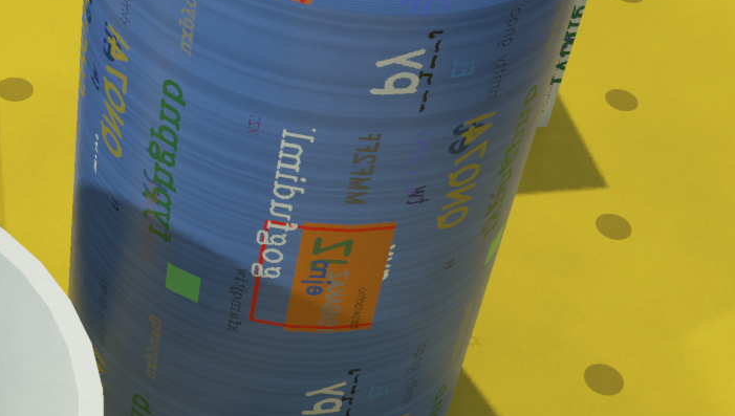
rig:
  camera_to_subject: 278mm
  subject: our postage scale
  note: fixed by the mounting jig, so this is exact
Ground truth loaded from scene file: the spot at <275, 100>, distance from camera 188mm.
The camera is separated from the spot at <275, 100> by 188mm.
